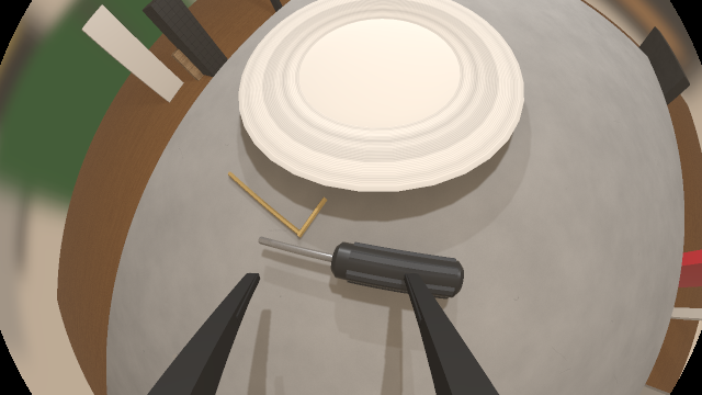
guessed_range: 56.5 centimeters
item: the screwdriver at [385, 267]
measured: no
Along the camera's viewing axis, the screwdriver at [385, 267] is 11.9 centimeters out.
